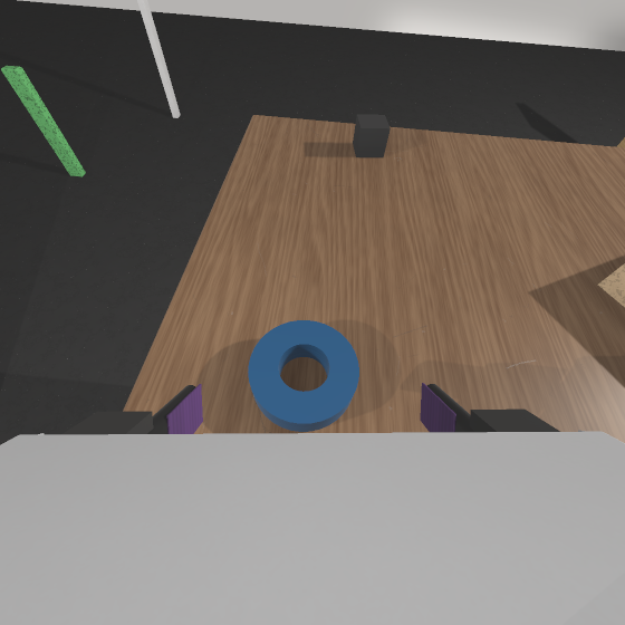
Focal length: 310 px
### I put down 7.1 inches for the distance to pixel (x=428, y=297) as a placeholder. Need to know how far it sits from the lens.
I'd say 9.9 inches.

